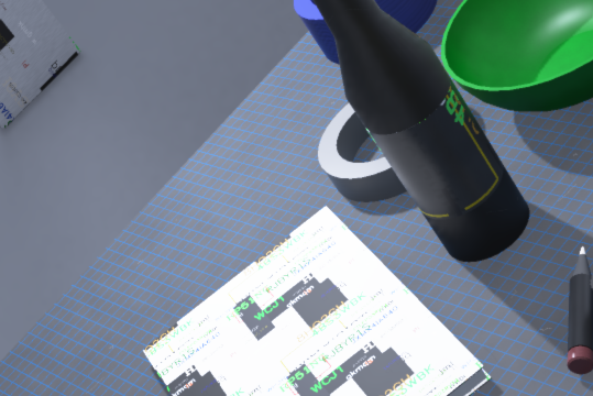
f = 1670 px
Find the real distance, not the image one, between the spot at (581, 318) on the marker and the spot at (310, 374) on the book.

0.18 m.

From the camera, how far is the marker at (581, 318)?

0.95 m.

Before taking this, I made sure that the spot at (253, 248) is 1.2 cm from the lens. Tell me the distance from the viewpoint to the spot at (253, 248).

It looks closer to 1.2 m, so I'd double-check that 1.2 cm.

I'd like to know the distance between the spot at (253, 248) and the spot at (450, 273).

0.19 m.

